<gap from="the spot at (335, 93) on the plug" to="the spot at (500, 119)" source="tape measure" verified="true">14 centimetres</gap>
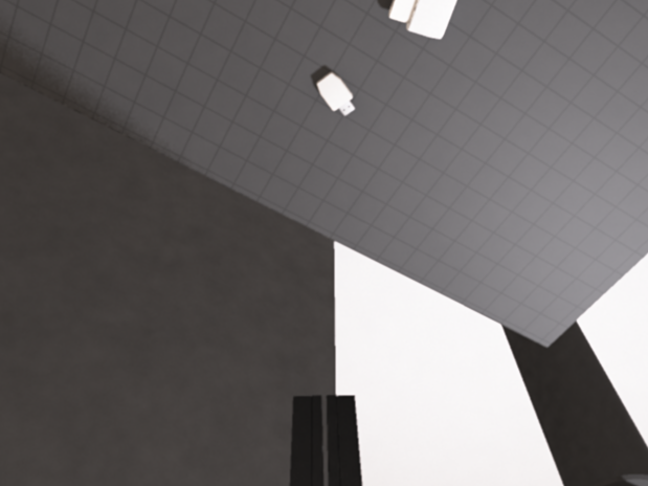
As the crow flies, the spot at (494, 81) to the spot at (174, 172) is 105.9 centimetres.
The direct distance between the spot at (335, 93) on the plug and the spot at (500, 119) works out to 14 centimetres.
